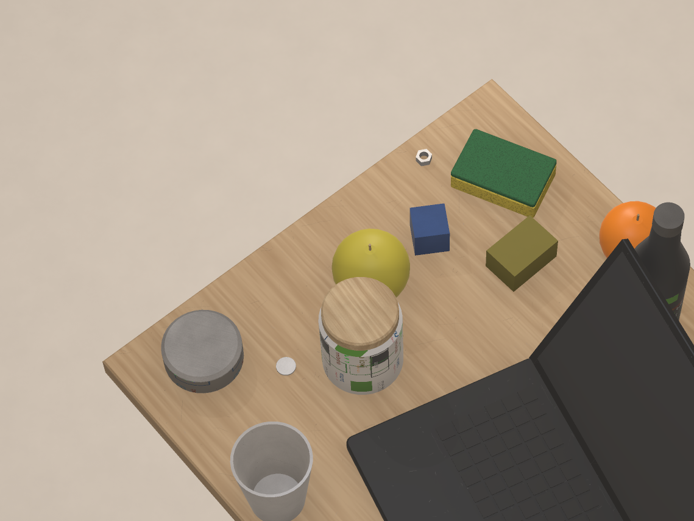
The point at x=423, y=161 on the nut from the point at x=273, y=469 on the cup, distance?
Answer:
Approx. 40cm.
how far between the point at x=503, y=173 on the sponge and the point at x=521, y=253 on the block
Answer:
Approx. 10cm.
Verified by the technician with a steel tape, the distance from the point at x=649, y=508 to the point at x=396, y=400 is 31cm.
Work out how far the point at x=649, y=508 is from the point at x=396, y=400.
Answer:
31cm.
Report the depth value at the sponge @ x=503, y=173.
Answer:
Approx. 252cm.
